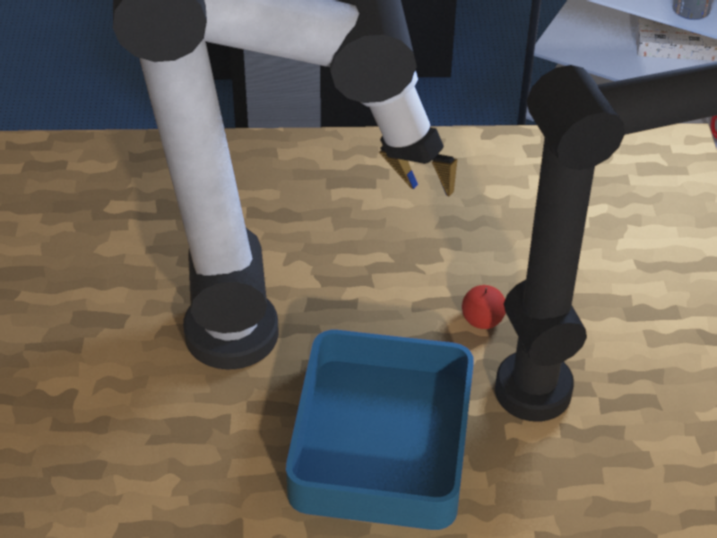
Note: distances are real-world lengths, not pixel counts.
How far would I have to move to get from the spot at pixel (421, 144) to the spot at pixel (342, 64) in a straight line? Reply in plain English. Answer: Roughly 0.17 metres in a straight line.
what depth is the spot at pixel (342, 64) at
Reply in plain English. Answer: It's about 1.65 metres away.
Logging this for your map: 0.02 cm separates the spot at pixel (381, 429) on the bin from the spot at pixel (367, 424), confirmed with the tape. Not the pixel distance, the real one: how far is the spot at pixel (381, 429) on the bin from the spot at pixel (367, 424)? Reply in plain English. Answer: 0.02 cm can't be right. It looks like about 0.02 metres.
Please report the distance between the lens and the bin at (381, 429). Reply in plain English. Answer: 1.88 metres, roughly.
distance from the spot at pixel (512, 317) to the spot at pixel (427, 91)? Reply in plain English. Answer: Around 1.85 metres.
